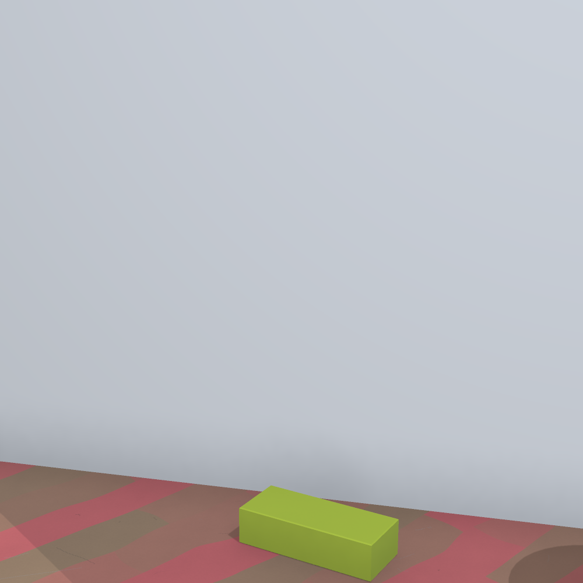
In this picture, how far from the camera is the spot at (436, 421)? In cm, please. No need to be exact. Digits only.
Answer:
48
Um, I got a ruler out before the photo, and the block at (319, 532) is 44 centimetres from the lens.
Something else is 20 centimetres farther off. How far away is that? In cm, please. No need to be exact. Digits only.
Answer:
64
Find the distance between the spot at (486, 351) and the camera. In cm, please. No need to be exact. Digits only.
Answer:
47
